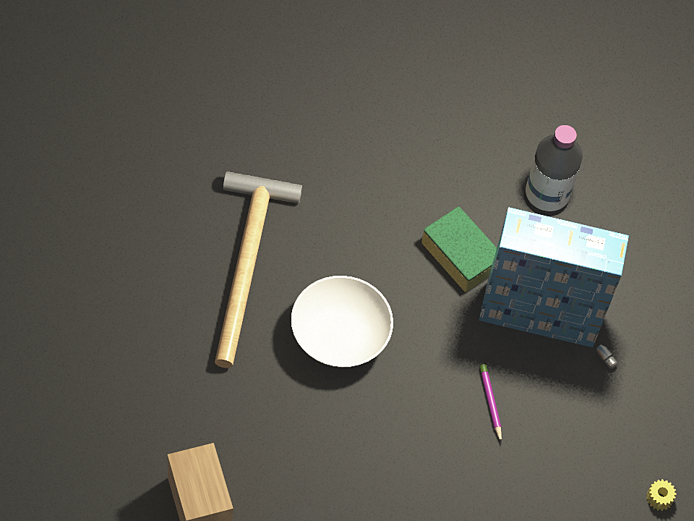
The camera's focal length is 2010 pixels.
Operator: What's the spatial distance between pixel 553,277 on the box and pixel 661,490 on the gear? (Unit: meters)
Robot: About 0.32 m.
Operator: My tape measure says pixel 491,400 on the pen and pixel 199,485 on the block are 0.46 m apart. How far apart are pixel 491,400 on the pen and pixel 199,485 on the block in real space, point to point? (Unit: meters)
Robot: 0.46 m.
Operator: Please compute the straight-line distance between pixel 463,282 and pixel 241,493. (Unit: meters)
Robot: About 0.47 m.
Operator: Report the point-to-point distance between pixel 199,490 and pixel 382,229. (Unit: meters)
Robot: About 0.54 m.
